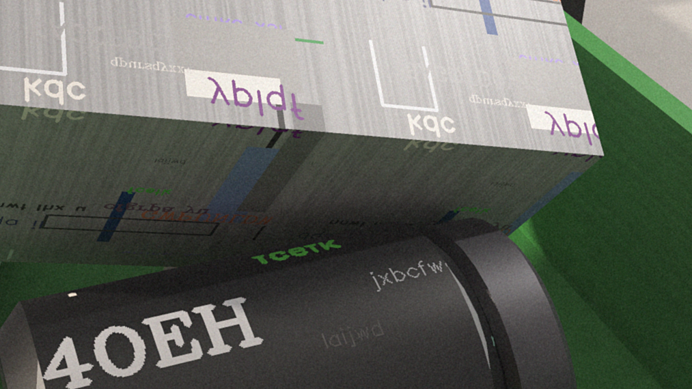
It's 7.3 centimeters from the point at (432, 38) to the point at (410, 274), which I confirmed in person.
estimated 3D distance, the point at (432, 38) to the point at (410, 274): 7.3 centimeters.
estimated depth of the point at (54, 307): 30.1 centimeters.
